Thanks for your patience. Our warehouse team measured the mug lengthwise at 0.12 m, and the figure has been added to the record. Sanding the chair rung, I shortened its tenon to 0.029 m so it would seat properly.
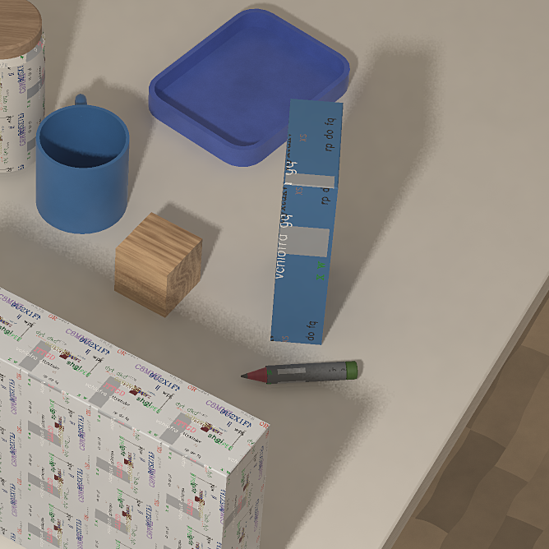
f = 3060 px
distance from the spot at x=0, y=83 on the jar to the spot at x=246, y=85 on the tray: 0.27 m
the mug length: 0.12 m
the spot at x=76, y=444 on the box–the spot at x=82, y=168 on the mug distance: 0.37 m
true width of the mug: 0.08 m
